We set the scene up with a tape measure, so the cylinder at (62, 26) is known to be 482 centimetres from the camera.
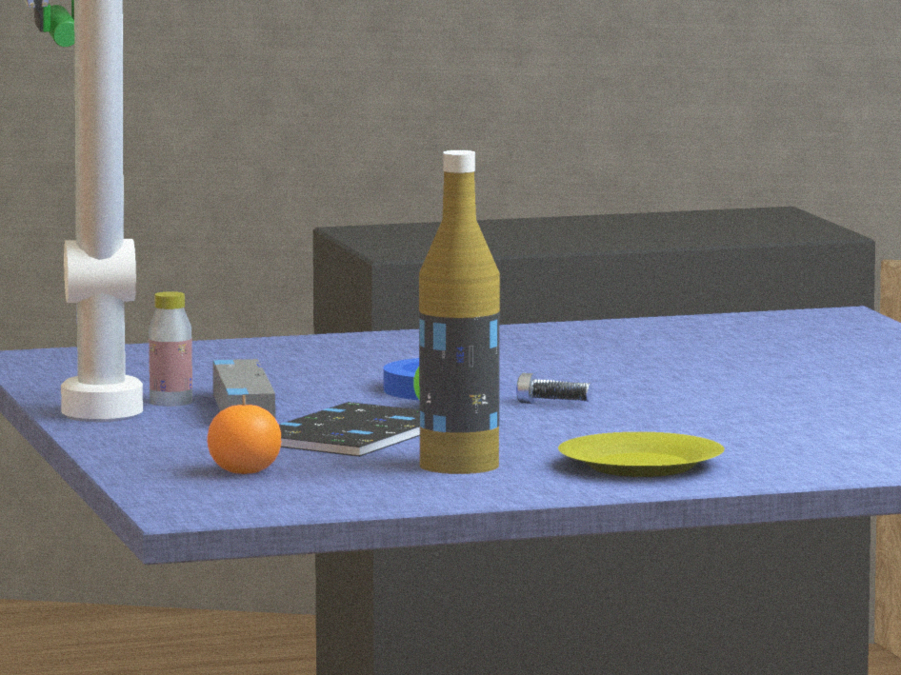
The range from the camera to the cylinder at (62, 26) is 482 centimetres.
